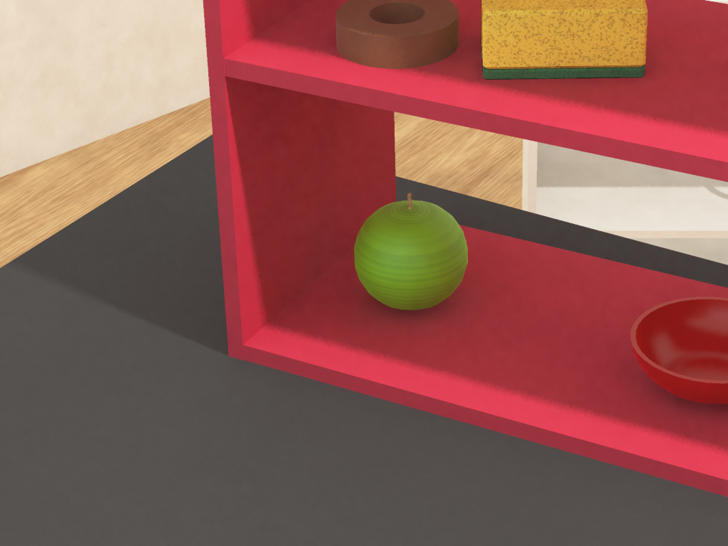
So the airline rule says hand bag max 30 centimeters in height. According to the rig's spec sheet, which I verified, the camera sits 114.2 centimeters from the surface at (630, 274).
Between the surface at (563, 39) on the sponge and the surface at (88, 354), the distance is 32.5 centimeters.
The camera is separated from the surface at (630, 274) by 114.2 centimeters.
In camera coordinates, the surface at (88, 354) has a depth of 110.1 centimeters.
